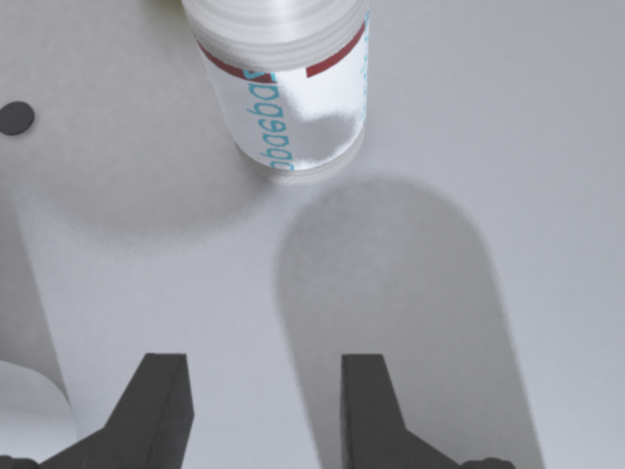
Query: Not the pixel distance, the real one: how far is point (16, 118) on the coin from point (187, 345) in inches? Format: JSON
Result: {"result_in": 5.8}
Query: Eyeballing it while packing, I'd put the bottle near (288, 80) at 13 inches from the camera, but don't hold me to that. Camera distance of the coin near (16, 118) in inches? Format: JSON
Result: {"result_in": 11}
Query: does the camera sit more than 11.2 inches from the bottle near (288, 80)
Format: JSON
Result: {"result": false}
